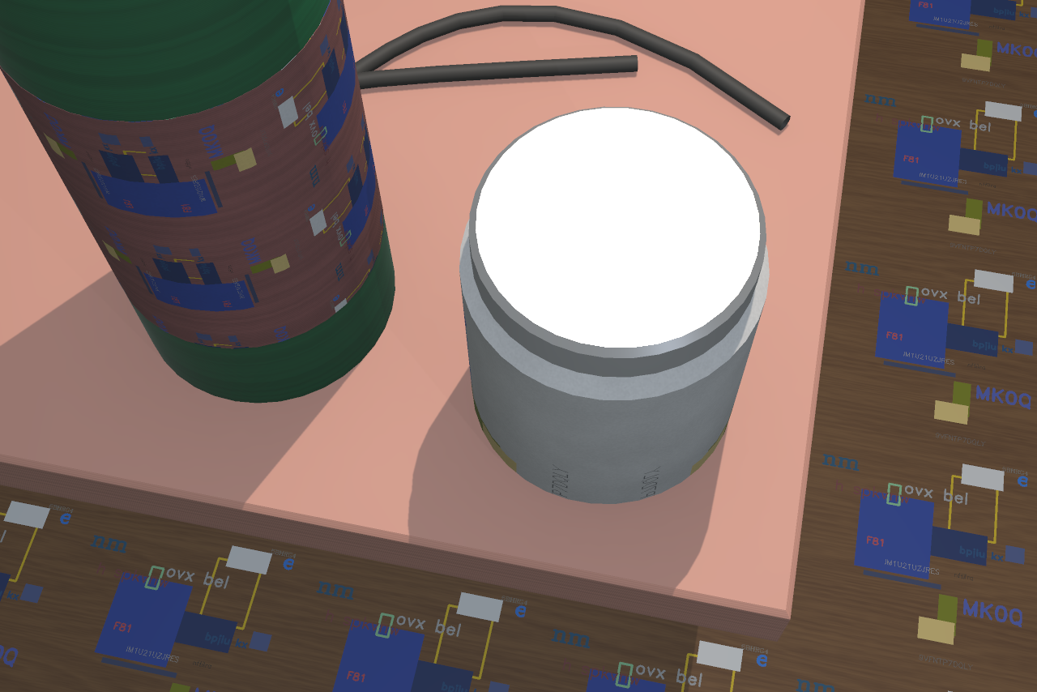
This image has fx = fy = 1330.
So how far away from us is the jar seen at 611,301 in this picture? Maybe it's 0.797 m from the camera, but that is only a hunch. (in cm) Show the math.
Real size ≈ 8.4 cm
Endpoints: (464, 316), (766, 292)
Size in the image = √((766 - 464)² + (316 - 292)²) = 303 px
Depth = focal length × real size / size in the image = 1330 × 8.4 / 303 = 36.9 cm
